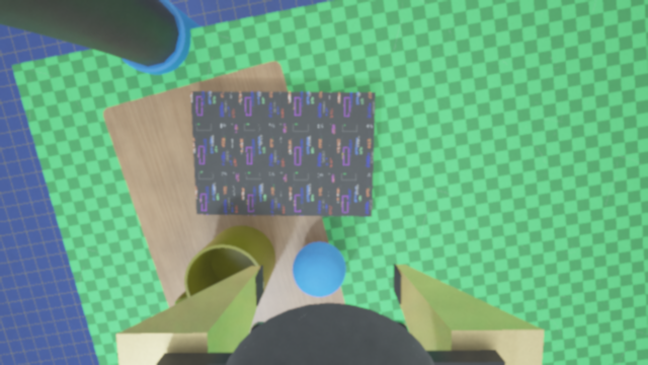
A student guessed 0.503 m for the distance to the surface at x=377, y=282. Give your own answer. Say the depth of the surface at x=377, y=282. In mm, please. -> 469mm
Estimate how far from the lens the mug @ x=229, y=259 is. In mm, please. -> 465mm
